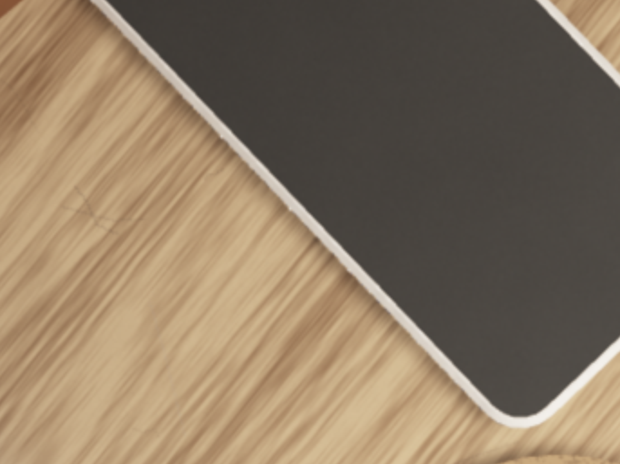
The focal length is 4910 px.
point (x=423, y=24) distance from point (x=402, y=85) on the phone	0.6 inches
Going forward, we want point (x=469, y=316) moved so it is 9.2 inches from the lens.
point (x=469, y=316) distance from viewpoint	42.6 inches
